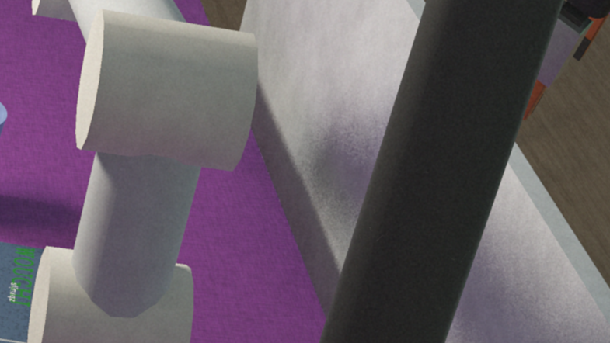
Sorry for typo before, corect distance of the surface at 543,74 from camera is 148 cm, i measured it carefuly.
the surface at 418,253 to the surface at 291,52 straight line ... 128.4 cm.
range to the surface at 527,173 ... 166.7 cm.
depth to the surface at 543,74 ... 148 cm.
